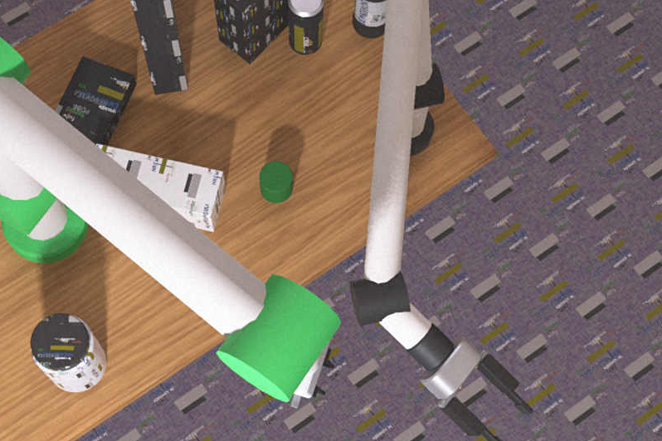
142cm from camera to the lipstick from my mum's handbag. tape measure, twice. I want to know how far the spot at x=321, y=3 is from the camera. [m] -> I'd say 1.83 m.
